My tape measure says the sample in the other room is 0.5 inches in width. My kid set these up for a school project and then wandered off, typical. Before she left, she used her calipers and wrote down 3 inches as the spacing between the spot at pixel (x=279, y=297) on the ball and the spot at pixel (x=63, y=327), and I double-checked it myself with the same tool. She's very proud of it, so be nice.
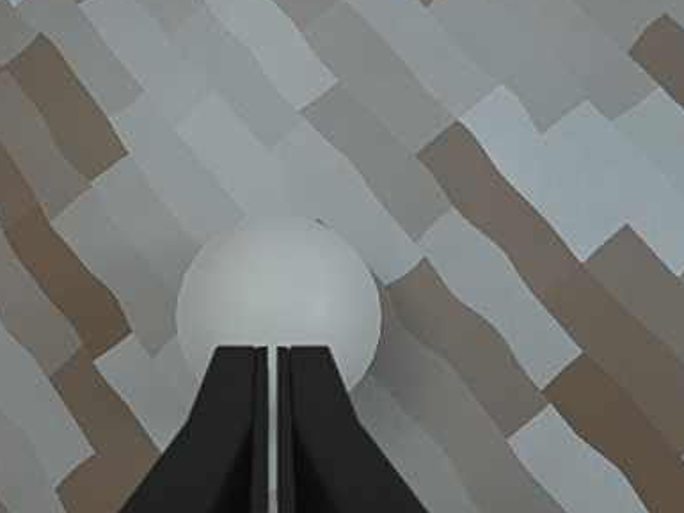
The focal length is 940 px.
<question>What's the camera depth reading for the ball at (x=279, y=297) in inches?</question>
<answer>6.9 inches</answer>
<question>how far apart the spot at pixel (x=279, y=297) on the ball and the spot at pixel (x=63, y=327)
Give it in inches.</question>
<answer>3 inches</answer>
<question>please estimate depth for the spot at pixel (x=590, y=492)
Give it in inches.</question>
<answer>8 inches</answer>
